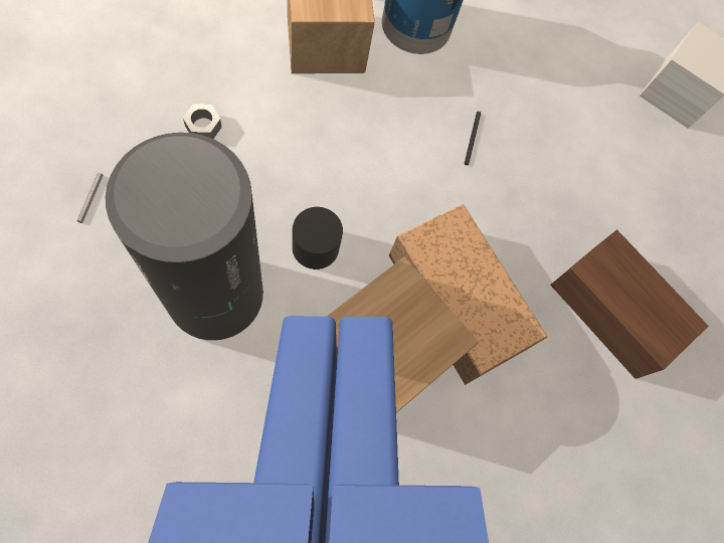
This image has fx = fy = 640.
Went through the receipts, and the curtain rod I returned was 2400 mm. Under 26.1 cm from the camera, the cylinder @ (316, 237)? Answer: No.
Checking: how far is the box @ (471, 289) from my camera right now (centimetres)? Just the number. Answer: 34.3
